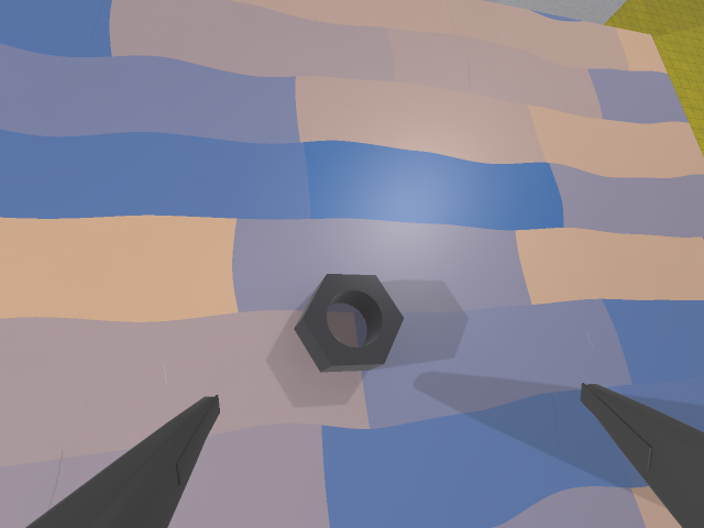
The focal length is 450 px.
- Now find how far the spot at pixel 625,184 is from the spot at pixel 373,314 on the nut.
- My estimate is 17.6 cm.
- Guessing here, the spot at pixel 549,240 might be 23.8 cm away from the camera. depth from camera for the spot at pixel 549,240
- I'd estimate 21.7 cm.
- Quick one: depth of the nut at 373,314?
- I'd estimate 16.6 cm.
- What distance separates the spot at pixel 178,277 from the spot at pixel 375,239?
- Around 7.9 cm.
